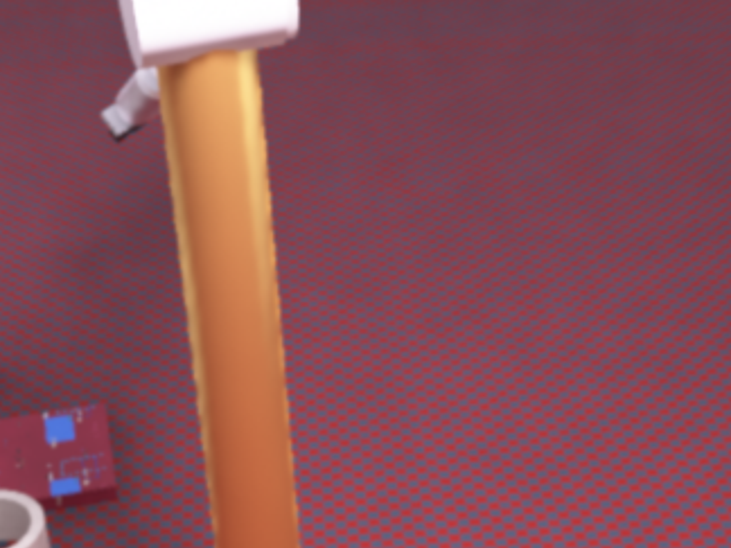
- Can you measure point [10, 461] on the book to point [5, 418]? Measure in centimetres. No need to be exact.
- About 9 centimeters.
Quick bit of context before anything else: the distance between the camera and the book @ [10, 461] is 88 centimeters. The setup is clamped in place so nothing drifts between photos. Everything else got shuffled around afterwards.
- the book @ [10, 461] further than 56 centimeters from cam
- Yes.
